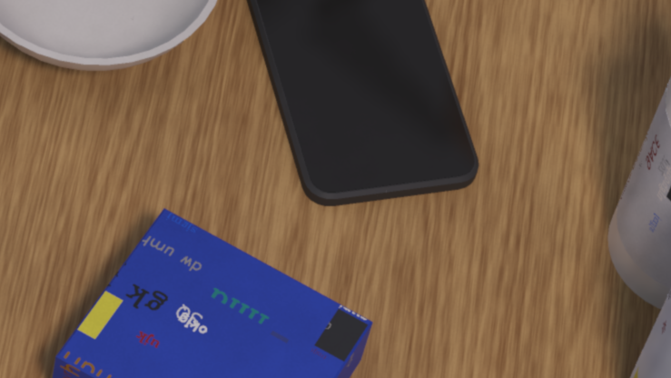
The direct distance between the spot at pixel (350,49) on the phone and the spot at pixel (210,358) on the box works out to 6.6 in.
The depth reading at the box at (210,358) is 41.3 in.
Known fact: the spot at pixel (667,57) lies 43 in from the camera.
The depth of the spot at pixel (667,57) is 43 in.
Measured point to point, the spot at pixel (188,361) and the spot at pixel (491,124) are 6.6 in apart.
